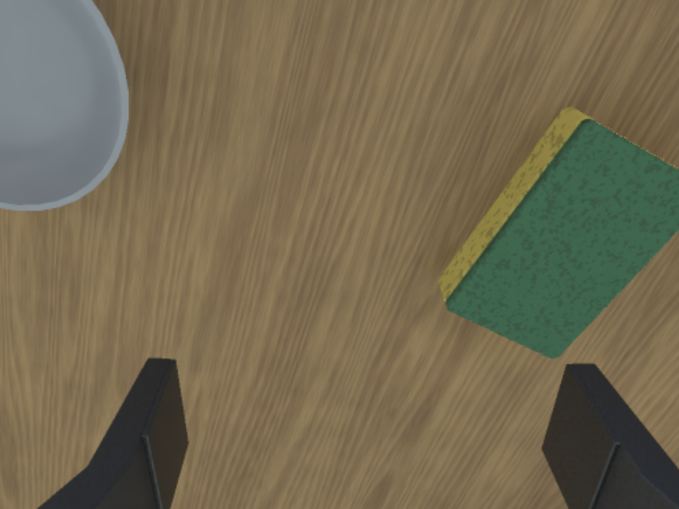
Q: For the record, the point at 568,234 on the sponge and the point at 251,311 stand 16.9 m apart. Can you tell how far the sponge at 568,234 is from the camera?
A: ~25.8 cm.
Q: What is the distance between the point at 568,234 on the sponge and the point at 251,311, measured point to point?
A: 16.9 m can't be right. It looks like about 16.9 cm.
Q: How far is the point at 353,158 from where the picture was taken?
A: ~27 cm.
